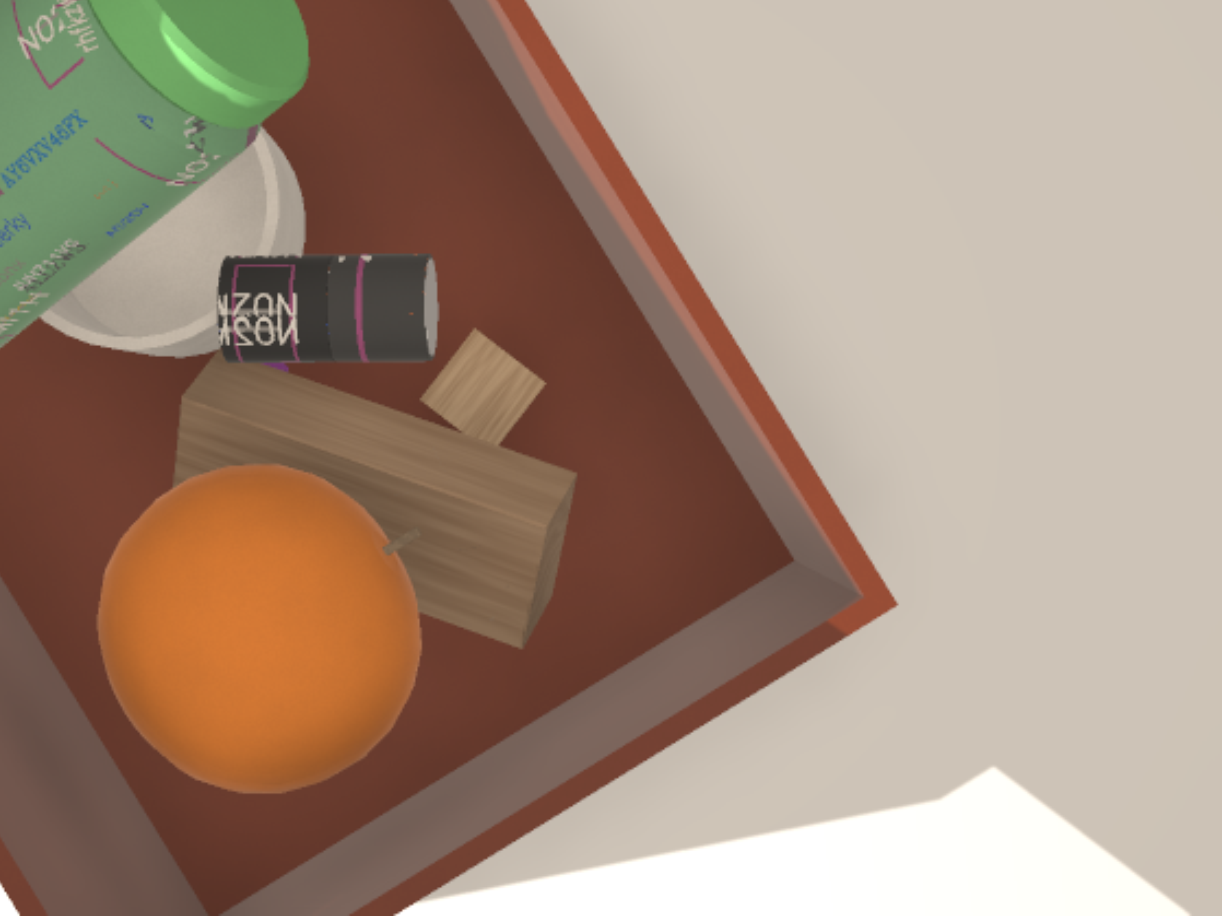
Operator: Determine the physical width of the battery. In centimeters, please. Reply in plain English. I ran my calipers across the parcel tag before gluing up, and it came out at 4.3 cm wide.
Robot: The span of the battery from edge to edge is 2.6 centimetres.
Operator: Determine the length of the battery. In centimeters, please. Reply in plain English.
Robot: Along its longest axis, the battery measures 5.2 centimetres.
